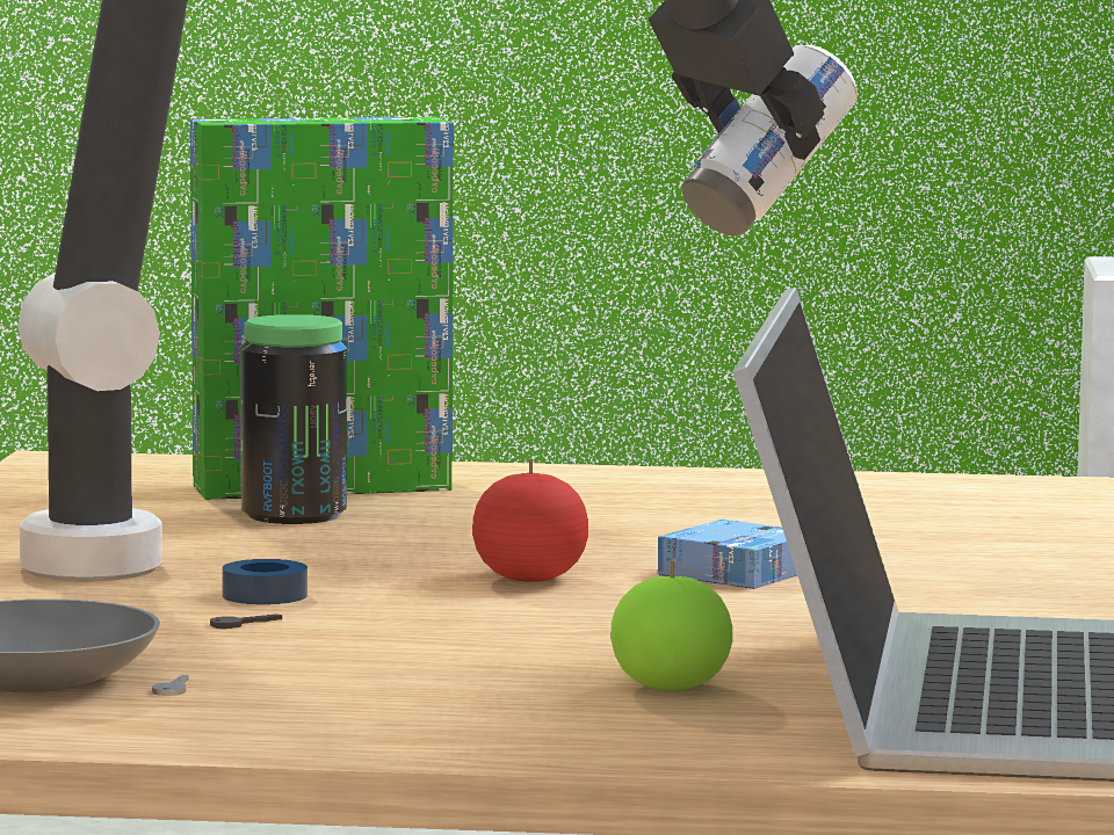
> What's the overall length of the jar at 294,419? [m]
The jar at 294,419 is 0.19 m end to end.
0.19 m.
